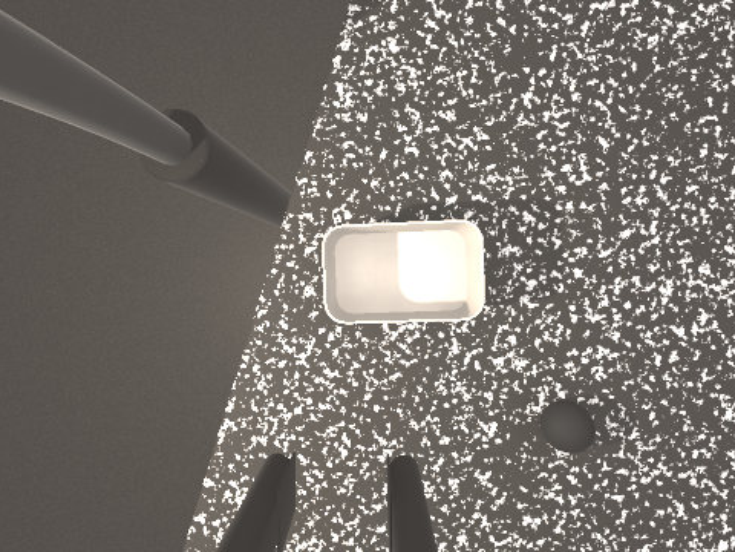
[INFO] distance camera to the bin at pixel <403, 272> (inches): 19.6
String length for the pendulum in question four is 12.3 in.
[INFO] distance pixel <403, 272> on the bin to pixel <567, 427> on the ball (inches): 9.7
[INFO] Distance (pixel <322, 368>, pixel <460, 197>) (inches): 10.6
